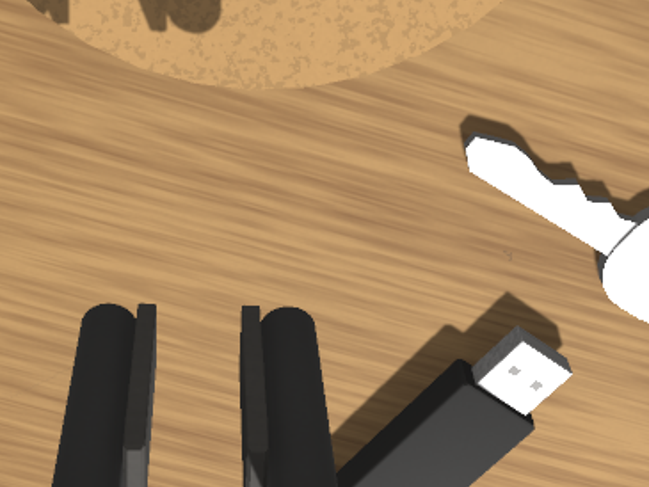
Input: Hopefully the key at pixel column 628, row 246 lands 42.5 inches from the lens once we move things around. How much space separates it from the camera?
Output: 7.4 inches.
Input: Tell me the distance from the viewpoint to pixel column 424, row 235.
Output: 7.4 inches.
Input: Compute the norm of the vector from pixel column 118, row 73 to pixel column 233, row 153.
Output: 0.9 inches.
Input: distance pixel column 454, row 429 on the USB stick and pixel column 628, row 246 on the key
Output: 1.8 inches.
